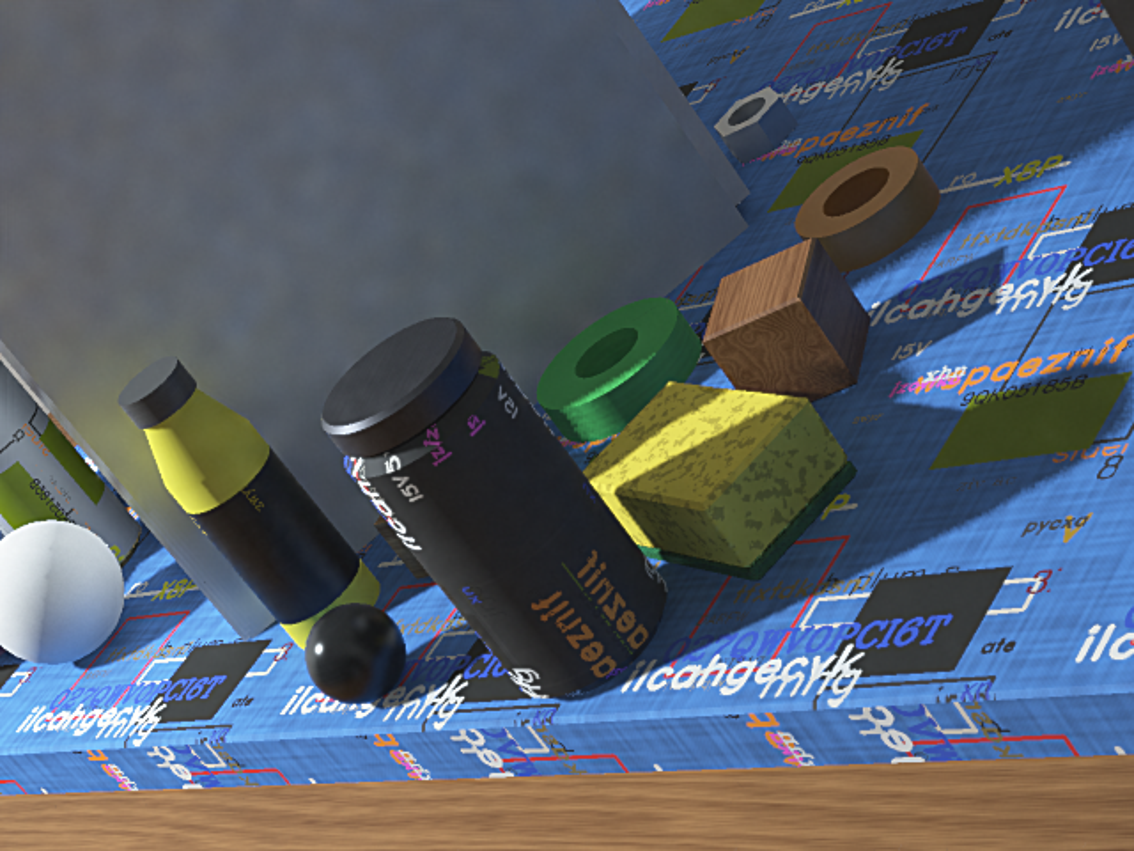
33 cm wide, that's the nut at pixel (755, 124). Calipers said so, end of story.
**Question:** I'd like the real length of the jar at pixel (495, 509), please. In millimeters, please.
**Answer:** Around 145 mm.

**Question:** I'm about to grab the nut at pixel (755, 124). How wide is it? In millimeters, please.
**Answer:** That 33 cm doesn't fit this picture. I'd estimate 33 mm.

